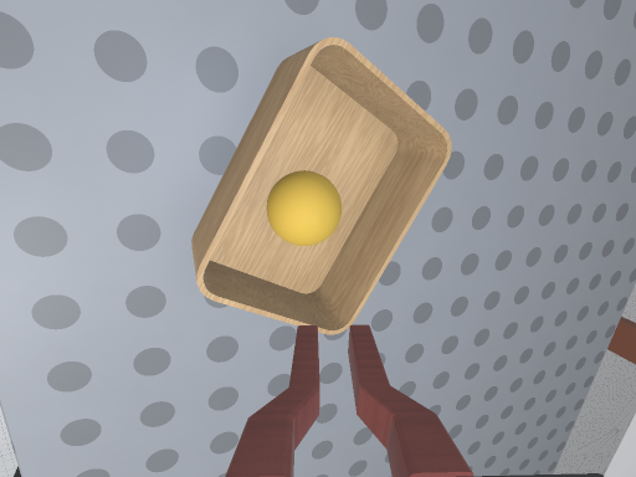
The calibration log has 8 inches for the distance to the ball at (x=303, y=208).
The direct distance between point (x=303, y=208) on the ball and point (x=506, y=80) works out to 9 inches.
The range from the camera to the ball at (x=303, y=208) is 8 inches.
